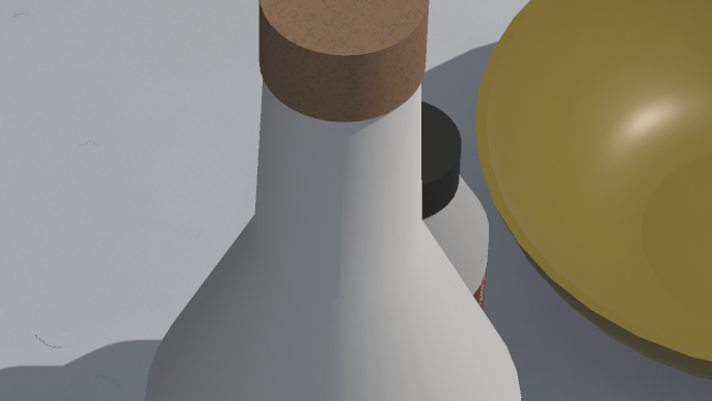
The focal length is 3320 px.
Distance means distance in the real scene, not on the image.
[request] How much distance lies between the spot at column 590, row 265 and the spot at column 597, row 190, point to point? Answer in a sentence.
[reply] Between the spot at column 590, row 265 and the spot at column 597, row 190, the distance is 3.1 cm.
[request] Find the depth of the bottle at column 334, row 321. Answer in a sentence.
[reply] The bottle at column 334, row 321 is at a depth of 62.4 cm.
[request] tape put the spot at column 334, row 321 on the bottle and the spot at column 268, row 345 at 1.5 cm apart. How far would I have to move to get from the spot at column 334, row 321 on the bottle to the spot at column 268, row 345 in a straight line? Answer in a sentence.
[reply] Measured in 3D, the distance from the spot at column 334, row 321 on the bottle to the spot at column 268, row 345 is 1.5 cm.
